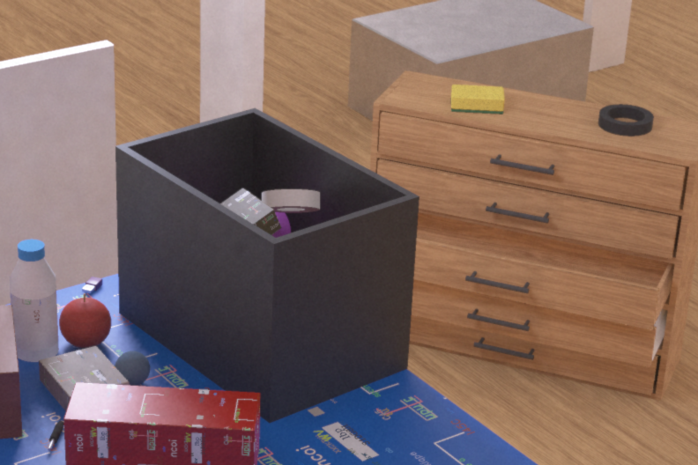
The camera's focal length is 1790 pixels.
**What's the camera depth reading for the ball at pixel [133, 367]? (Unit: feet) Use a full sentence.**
The distance between the lens and the ball at pixel [133, 367] is 6.5 feet.

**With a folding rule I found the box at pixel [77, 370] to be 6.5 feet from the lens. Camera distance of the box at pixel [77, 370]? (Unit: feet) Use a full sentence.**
In camera coordinates, the box at pixel [77, 370] has a depth of 6.5 feet.

